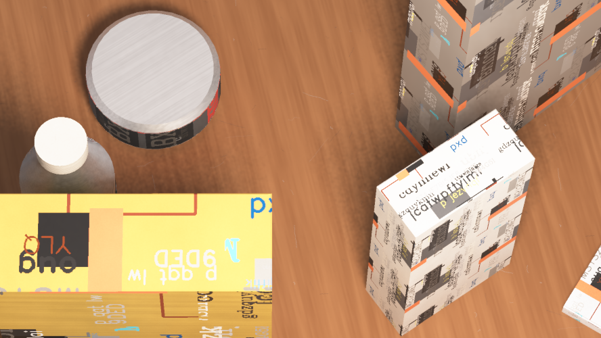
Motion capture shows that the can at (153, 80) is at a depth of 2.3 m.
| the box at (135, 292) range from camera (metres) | 2 |
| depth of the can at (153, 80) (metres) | 2.3 |
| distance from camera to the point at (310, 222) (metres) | 2.3 |
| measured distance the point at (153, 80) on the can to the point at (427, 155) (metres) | 0.32 |
